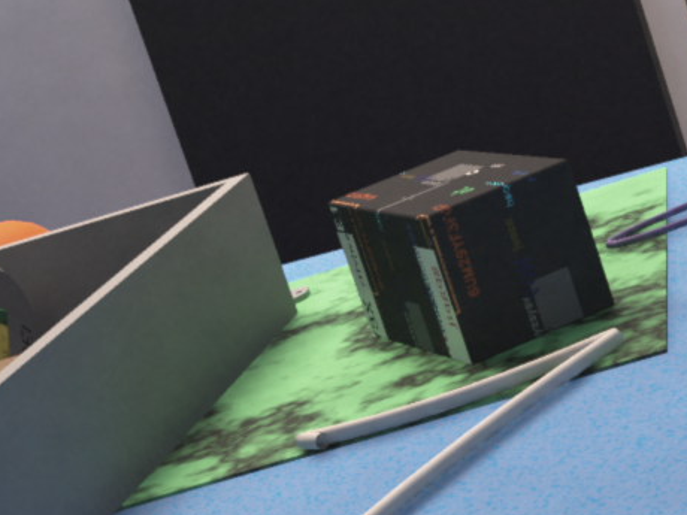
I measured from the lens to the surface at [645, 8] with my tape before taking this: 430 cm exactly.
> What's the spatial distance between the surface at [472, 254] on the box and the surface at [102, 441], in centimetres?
Approximately 17 cm
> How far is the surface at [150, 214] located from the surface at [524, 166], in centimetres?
Approximately 26 cm
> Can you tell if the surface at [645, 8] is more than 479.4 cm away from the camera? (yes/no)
No
